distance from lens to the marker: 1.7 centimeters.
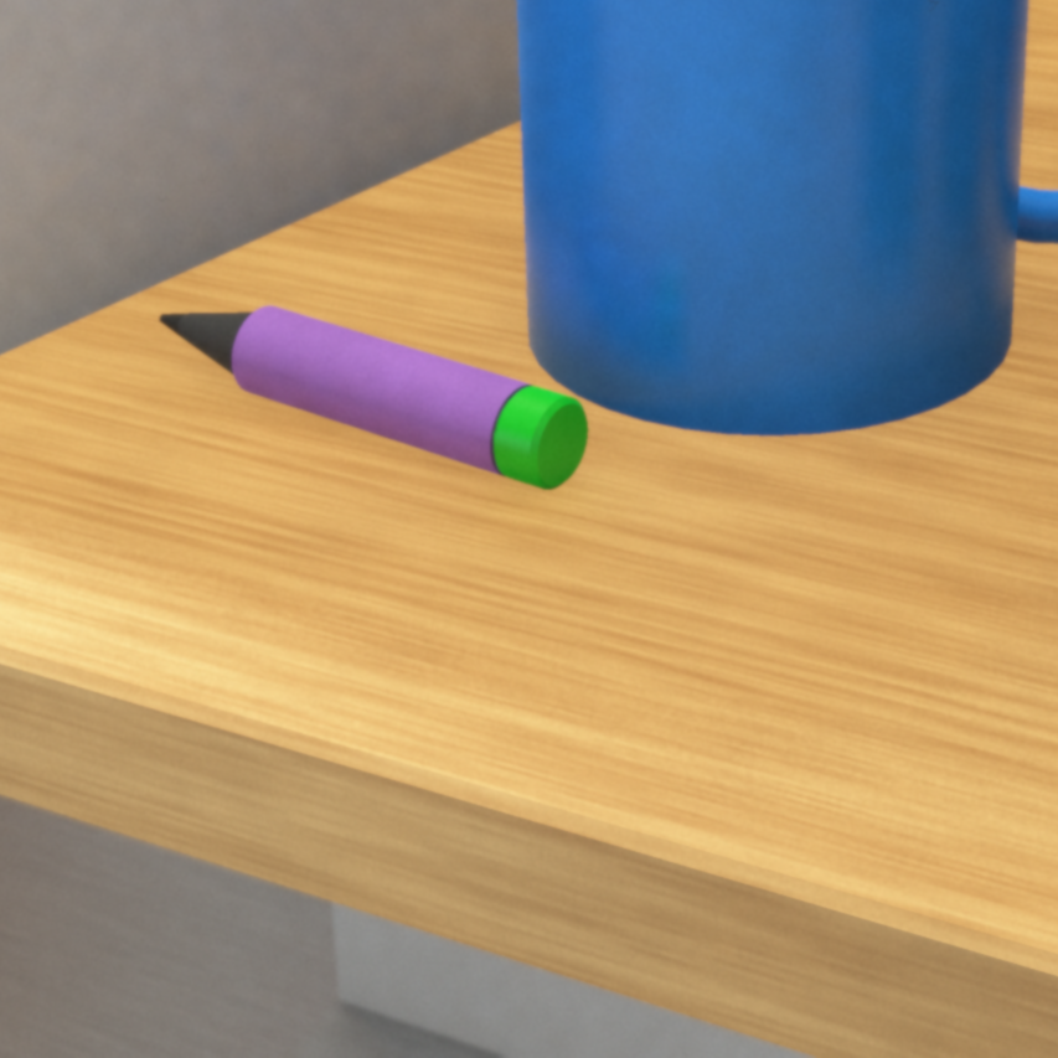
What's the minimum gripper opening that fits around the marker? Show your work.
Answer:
1.7 centimeters can't be right, so I'll go by the picture.
Depth ≈ 52.7 cm
Edges: (358, 428), (385, 340)
Size in the image = √((385 − 358)² + (428 − 340)²) = 92 px
Focal length ≈ 2970 px
Actual size = depth × size in the image / focal length = 52.7 × 92 / 2970 = 1.6 cm
